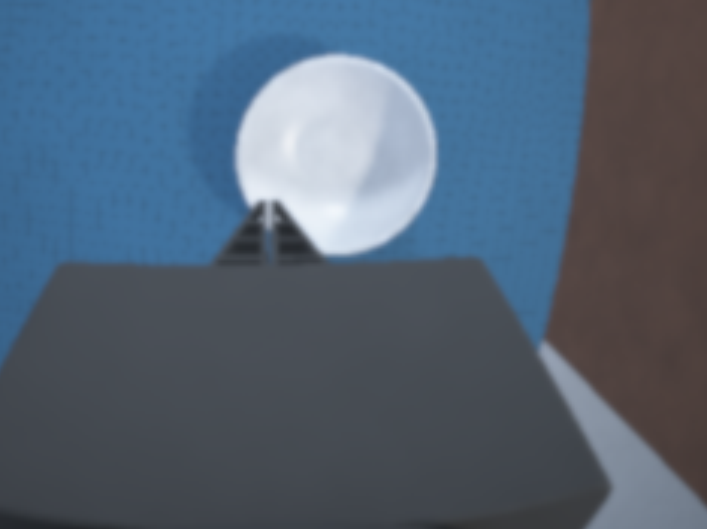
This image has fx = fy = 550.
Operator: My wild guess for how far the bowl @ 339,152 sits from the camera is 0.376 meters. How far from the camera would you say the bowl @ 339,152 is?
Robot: 0.453 meters.
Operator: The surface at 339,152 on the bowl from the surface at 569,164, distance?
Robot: 0.224 meters.
